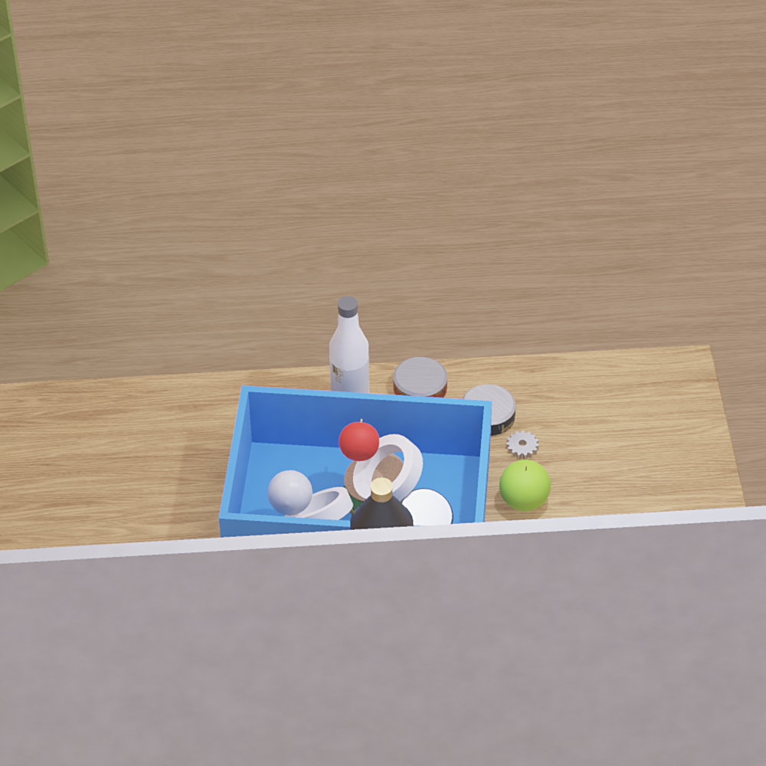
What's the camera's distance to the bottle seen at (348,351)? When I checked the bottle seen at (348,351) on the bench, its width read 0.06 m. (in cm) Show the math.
Physical size: about 6.0 cm (as stated)
Edge pixels: (329, 344), (368, 344)
Apparent size = 368 - 329 = 39 px
Focal length: about 2360 px
Depth = focal length * physical size / apparent size = 2360 * 6.0 / 39 = 363.1 cm
